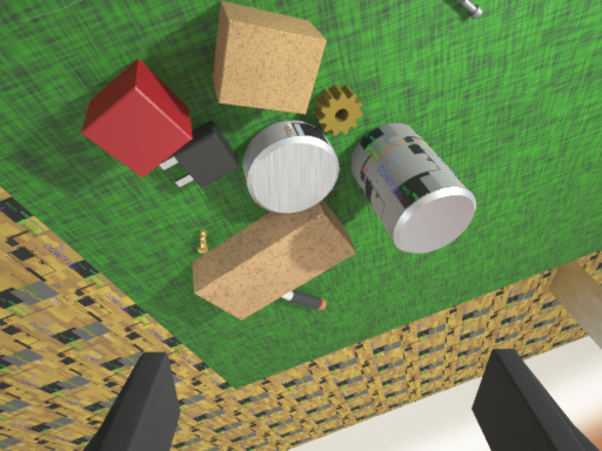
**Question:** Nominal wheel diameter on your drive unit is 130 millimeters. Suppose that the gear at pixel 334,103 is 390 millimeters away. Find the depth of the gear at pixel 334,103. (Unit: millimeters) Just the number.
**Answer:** 390

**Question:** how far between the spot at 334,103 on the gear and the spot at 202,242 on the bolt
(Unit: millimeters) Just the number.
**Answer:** 245

